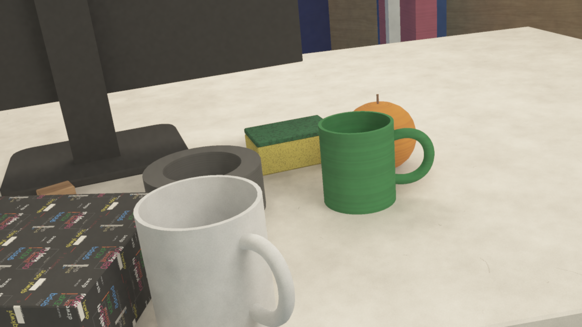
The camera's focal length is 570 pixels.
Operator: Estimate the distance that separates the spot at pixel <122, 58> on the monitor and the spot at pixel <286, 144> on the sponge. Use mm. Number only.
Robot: 241
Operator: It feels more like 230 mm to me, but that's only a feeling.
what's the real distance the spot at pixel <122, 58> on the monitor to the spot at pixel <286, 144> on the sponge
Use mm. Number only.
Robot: 241
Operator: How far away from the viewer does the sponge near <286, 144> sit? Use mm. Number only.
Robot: 636
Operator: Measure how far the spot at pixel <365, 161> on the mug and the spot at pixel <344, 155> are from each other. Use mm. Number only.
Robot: 19
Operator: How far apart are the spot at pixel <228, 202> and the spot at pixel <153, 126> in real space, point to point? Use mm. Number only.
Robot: 450
